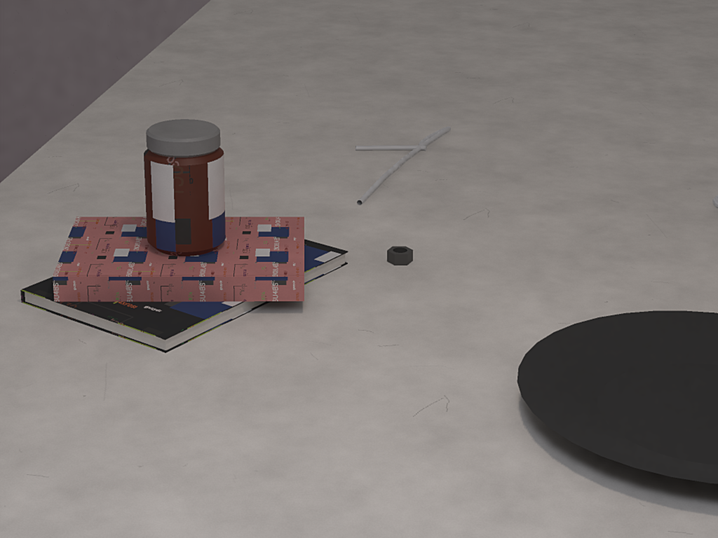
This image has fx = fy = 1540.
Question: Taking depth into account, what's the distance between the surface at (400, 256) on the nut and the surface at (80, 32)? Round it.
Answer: ~251 cm

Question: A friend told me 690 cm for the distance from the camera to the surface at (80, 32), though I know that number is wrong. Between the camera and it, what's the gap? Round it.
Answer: ~364 cm

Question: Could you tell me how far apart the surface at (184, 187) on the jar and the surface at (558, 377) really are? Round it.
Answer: ~33 cm

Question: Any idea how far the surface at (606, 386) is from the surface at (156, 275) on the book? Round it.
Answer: ~35 cm

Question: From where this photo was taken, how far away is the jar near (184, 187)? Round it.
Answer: ~119 cm

